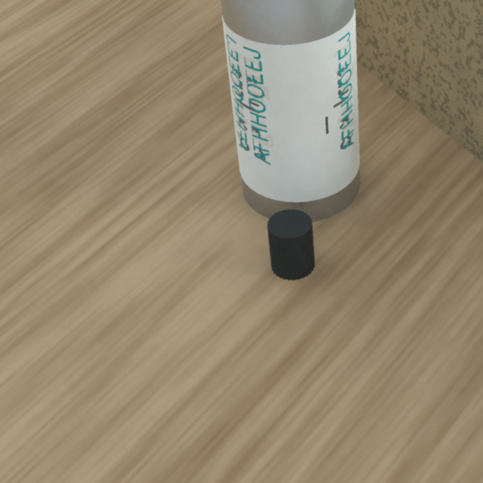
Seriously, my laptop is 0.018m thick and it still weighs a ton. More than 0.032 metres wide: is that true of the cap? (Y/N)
N.

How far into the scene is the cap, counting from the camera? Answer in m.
0.6 metres.

